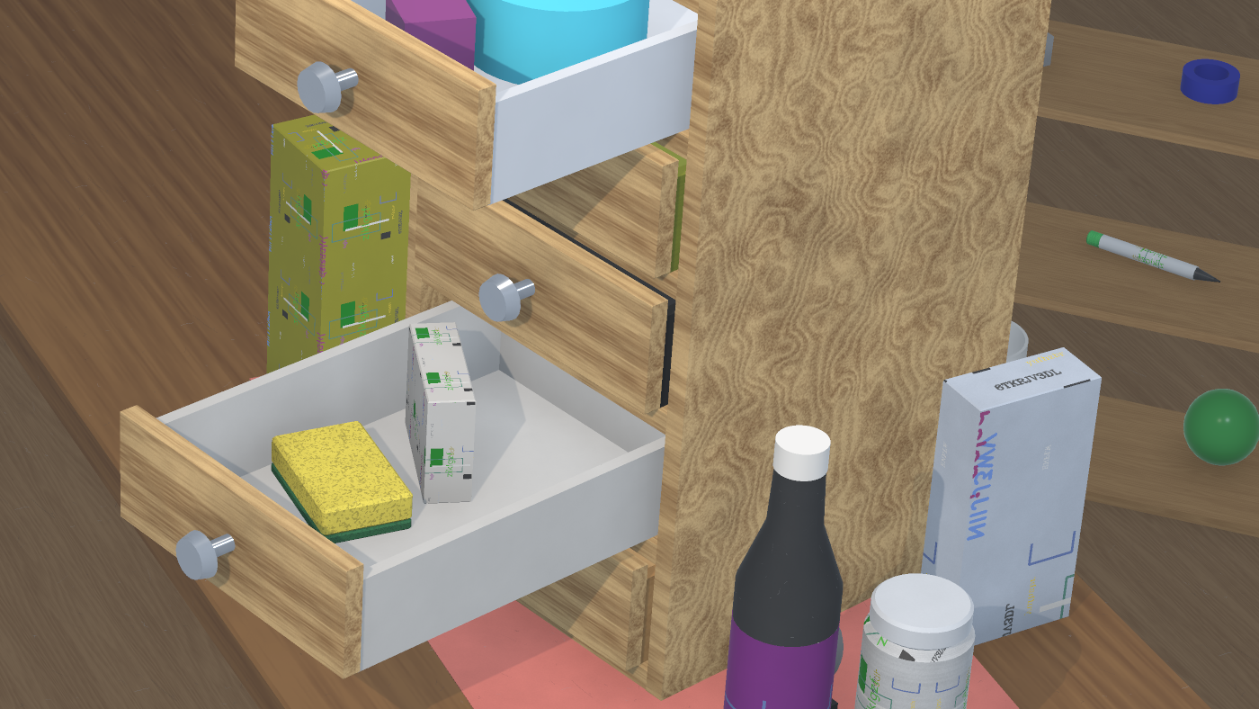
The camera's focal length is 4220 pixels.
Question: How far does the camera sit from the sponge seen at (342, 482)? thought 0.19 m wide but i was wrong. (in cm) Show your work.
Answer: Physical size ≈ 6.4 cm
Edges: (287, 493), (395, 472)
Apparent size = sqrt((395 - 287)^2 + (493 - 472)^2) = 110 px
Depth = focal length * physical size / apparent size = 4220 * 6.4 / 110 = 245.5 cm
